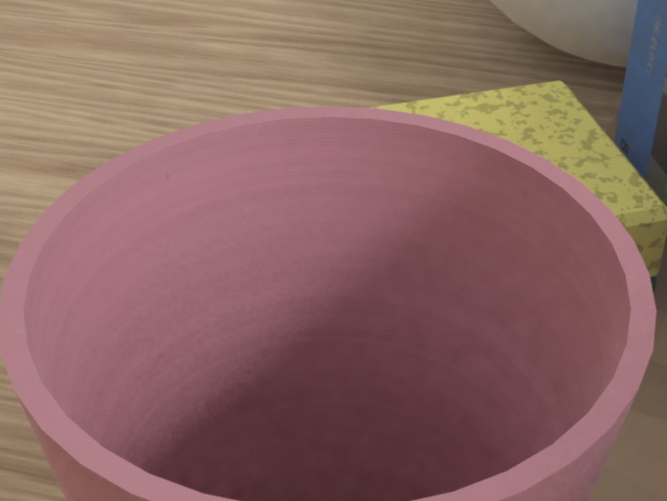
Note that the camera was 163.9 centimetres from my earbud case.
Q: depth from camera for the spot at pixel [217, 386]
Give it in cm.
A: 19.2 centimetres.
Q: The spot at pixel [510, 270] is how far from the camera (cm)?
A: 17.4 centimetres.
